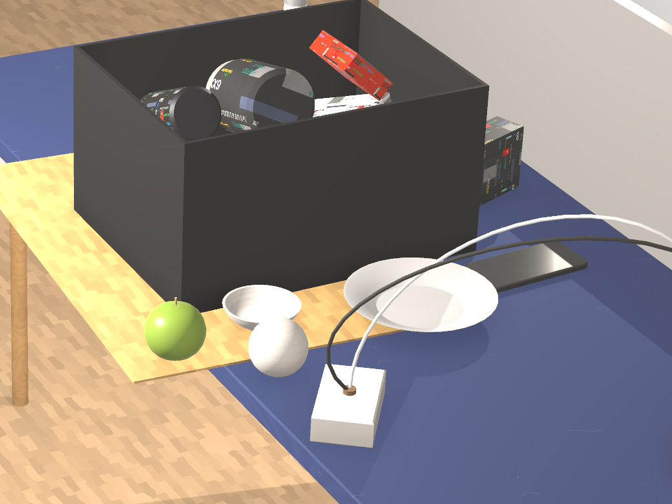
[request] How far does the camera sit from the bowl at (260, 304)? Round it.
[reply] 2.9 m
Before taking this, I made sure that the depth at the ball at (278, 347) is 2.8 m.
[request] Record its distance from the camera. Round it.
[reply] 2.8 m
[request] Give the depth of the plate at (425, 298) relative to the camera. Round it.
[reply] 3 m
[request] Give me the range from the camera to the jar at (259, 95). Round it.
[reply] 3 m
